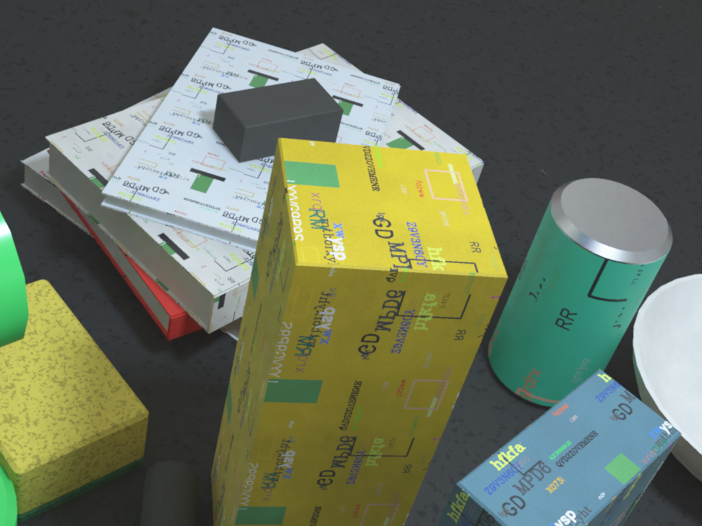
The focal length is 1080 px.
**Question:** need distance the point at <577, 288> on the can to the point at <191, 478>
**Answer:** 21.5 cm

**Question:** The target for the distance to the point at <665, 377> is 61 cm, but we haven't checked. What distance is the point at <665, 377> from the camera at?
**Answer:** 63.5 cm

